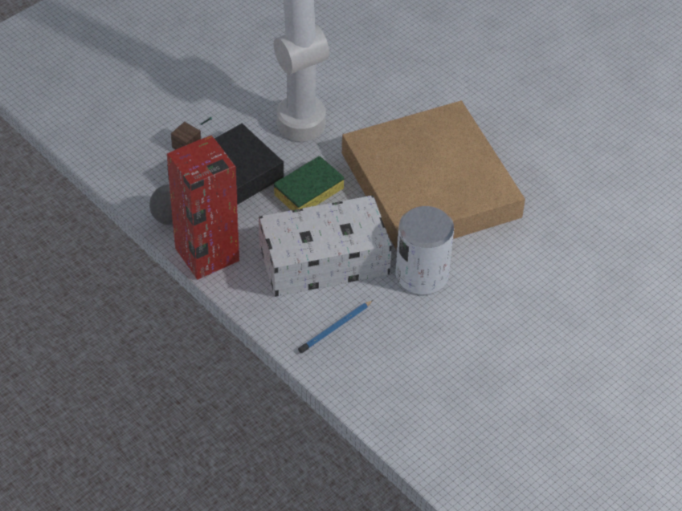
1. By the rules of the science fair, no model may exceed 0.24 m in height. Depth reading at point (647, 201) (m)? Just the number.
2.36
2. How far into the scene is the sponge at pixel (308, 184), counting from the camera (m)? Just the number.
2.34
